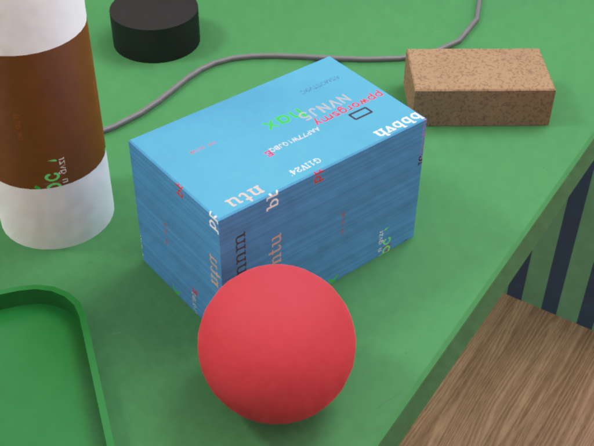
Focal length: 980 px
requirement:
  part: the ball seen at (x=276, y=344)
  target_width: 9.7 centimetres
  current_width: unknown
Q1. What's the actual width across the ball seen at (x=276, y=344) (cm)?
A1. 6.5 centimetres

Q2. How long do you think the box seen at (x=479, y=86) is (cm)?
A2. 9 centimetres

